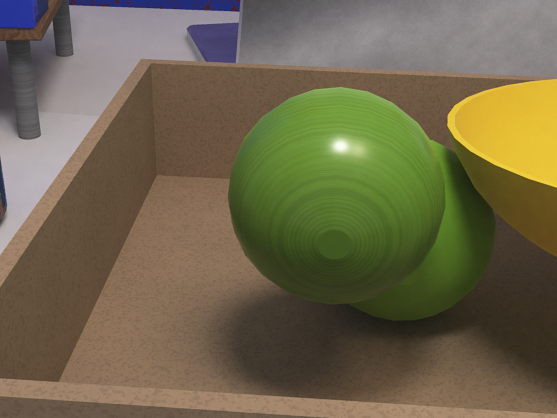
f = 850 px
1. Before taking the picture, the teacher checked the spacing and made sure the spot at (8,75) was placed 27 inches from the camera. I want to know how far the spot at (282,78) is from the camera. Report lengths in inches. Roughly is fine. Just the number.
19
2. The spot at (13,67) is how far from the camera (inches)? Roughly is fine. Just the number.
22
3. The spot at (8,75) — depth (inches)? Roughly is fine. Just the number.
27
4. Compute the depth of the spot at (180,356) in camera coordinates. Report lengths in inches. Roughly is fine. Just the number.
14
